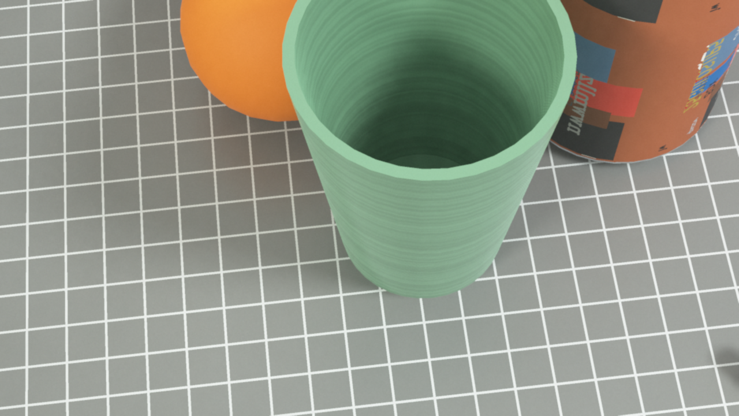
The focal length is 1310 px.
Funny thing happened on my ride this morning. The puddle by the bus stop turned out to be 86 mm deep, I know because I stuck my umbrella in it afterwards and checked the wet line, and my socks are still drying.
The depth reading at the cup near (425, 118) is 390 mm.
